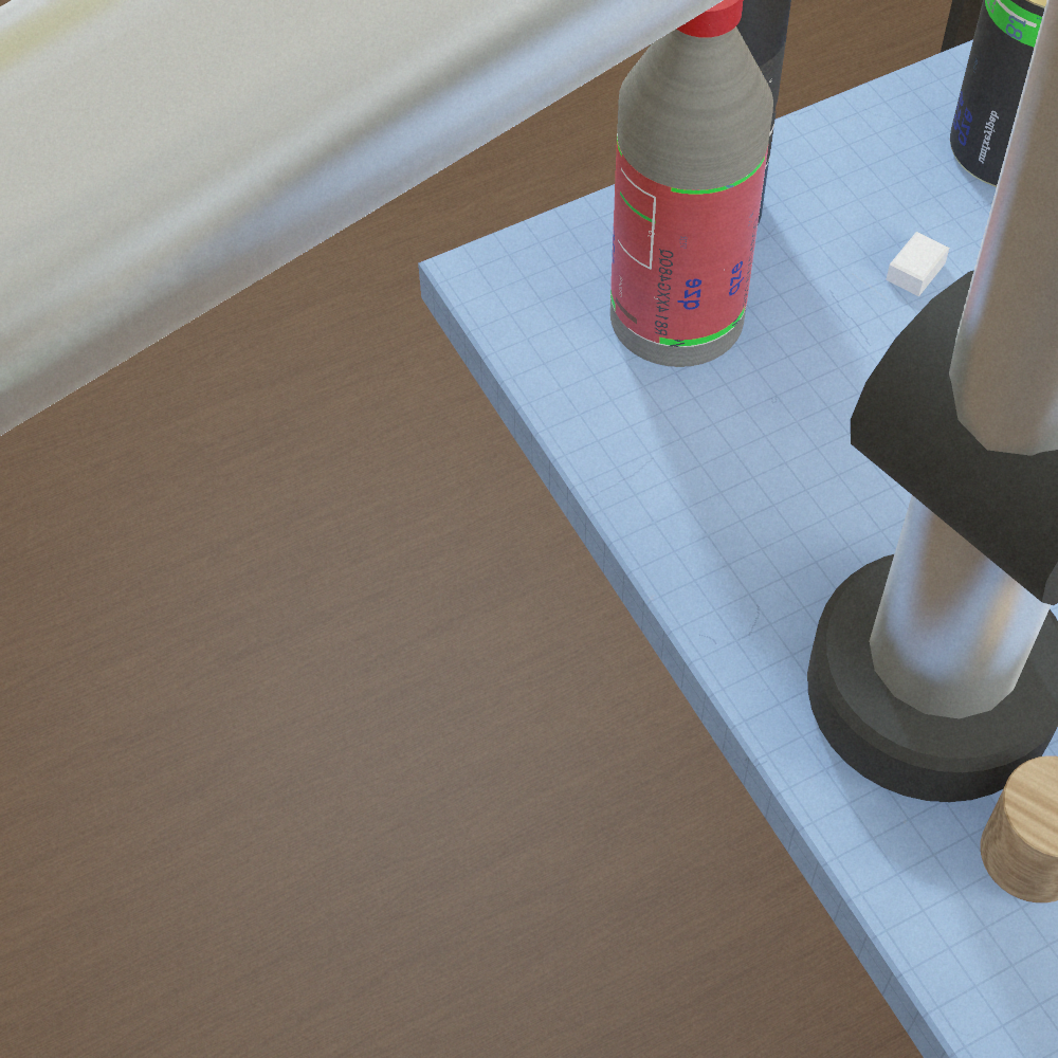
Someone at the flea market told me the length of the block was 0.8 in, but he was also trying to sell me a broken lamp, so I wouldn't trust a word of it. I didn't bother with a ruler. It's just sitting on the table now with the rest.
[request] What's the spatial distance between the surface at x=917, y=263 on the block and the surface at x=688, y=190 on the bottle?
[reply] 6.5 in
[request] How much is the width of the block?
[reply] 0.8 in
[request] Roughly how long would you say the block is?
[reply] 1.1 in
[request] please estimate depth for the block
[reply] 34.2 in
